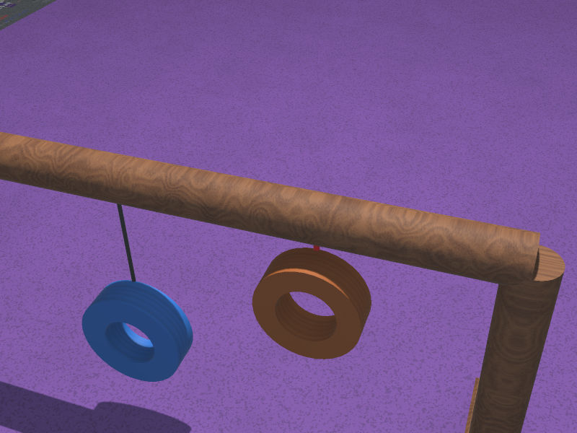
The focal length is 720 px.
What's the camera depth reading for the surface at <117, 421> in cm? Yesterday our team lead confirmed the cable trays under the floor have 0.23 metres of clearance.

46.4

